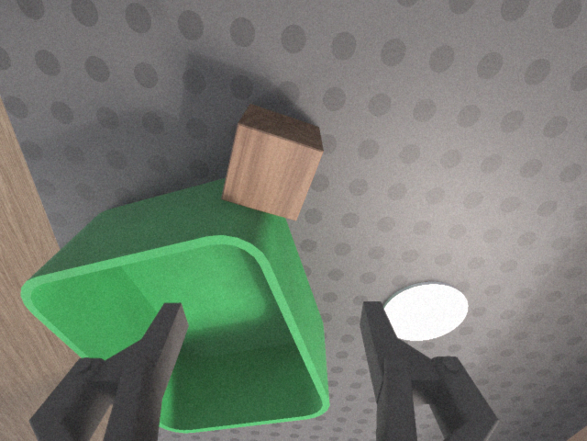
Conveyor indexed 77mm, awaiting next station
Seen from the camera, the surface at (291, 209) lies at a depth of 209mm.
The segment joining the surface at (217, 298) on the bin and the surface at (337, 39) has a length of 269mm.
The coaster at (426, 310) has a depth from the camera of 335mm.
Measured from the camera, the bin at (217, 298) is 332mm away.
